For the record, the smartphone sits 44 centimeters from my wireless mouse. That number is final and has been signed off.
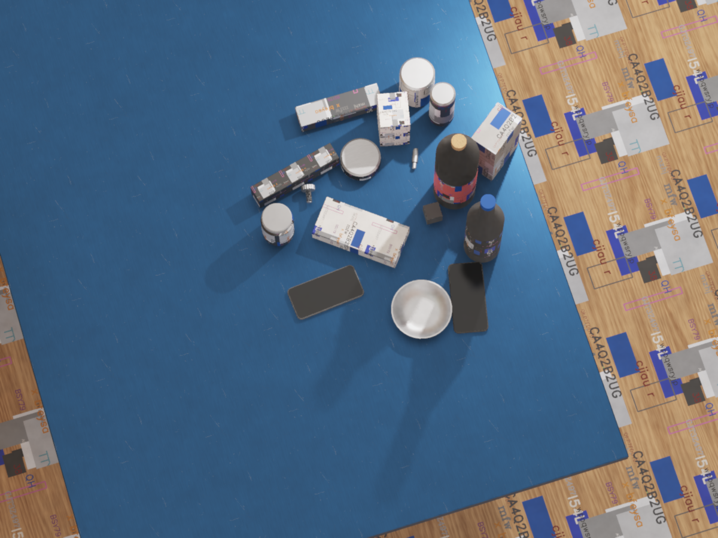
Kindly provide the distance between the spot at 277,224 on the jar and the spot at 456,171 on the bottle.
39 centimeters.
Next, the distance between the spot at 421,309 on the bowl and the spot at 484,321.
13 centimeters.
